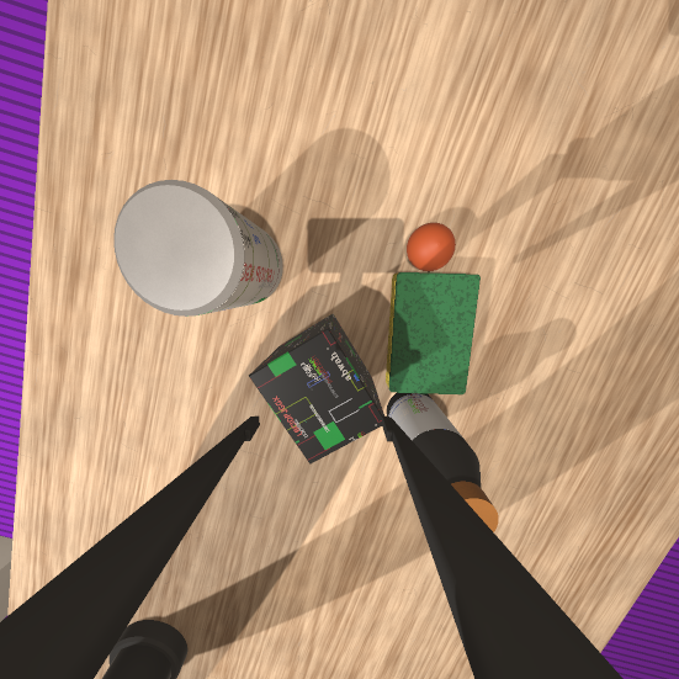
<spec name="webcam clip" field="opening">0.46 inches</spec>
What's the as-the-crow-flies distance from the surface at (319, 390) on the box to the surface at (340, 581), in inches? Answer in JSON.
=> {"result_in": 12}
